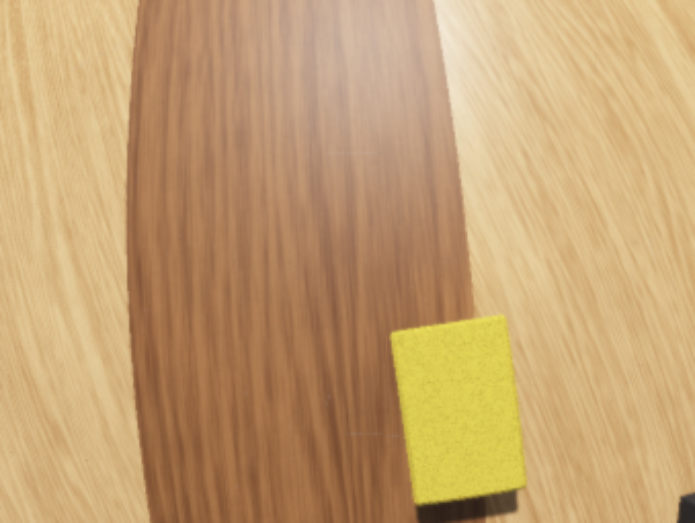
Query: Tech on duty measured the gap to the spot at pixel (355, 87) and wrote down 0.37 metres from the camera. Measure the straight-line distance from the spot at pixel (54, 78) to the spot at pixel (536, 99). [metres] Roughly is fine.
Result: 0.4 metres
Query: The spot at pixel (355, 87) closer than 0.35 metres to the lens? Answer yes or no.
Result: no
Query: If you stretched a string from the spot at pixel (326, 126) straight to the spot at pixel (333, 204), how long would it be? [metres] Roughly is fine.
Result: 0.06 metres
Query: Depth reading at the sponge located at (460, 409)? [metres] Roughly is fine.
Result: 0.29 metres
